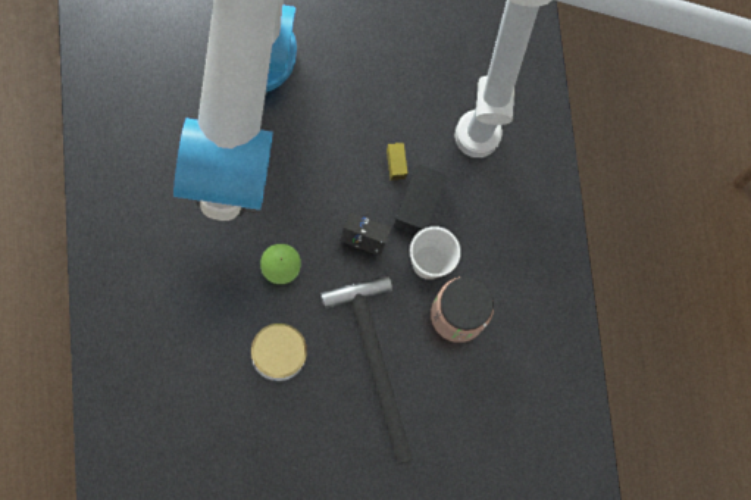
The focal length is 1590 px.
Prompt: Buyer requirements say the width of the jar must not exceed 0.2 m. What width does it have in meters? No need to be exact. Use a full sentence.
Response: Width-wise, the jar comes in at 0.1 m.

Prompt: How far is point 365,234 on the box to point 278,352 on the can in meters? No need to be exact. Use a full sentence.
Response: Taking depth into account, point 365,234 on the box and point 278,352 on the can are 0.2 m apart.

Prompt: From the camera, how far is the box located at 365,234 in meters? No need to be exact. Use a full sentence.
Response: The box located at 365,234 has a depth from the camera of 2.5 m.

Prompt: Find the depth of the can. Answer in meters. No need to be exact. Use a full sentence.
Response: The distance between the lens and the can is 2.4 m.

